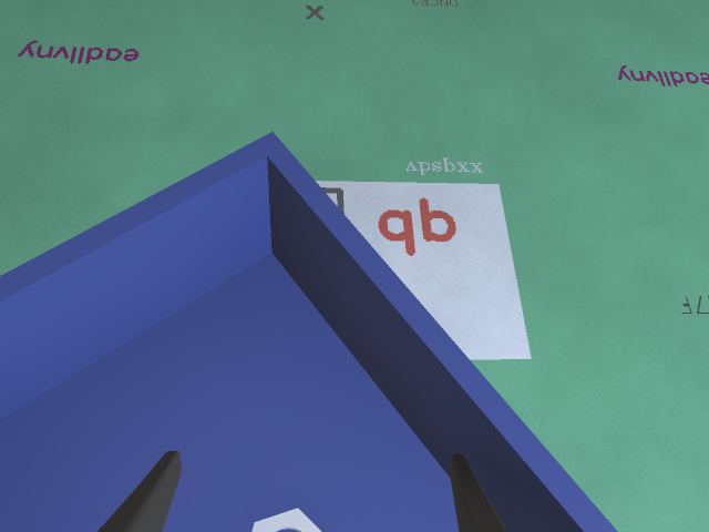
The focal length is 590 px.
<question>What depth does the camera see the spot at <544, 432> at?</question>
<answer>roughly 17.6 centimeters</answer>
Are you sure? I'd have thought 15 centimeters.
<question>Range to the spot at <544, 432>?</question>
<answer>roughly 17.6 centimeters</answer>
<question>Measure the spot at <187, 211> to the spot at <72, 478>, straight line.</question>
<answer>roughly 7.8 centimeters</answer>
